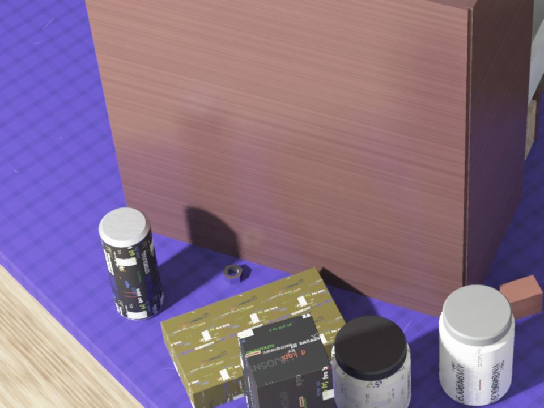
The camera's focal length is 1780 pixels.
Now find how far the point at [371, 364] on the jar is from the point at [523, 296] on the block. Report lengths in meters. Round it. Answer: Somewhere around 0.2 m.
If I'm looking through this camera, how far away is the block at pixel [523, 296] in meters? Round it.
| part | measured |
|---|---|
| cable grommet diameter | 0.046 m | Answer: Estimated at 1.9 m.
